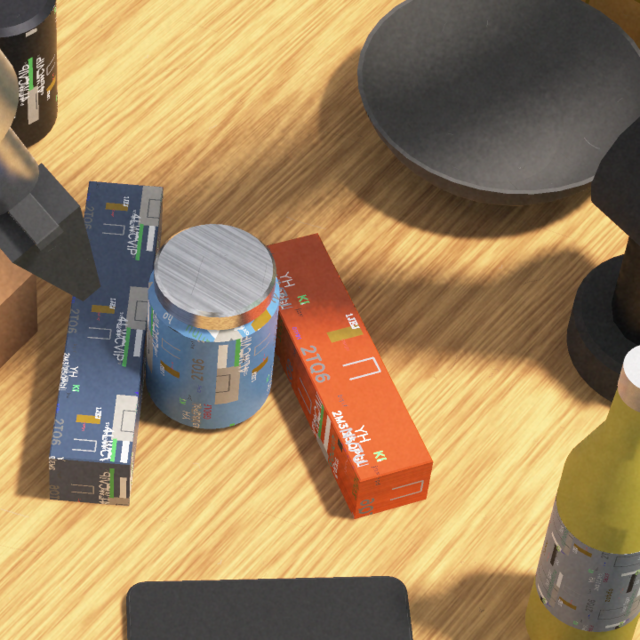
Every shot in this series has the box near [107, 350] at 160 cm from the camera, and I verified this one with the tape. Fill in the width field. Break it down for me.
Distance ≈ 160.0 cm (as stated)
Edge pixels: (66, 338), (146, 347)
Span in pixels = √((146 − 66)² + (347 − 338)²) = 81 px
Focal length ≈ 2430 px
Actual span = distance × span in pixels / focal length = 160.0 × 81 / 2430 = 5.3 cm
